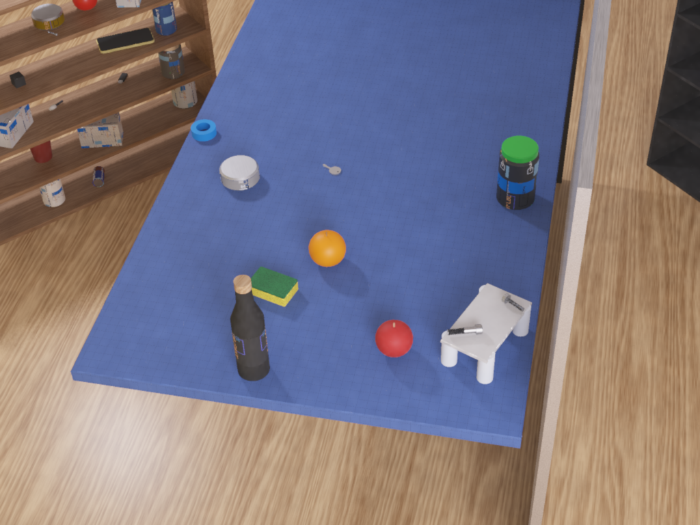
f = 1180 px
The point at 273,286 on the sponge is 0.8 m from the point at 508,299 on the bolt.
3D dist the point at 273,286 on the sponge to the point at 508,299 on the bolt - 0.8 m
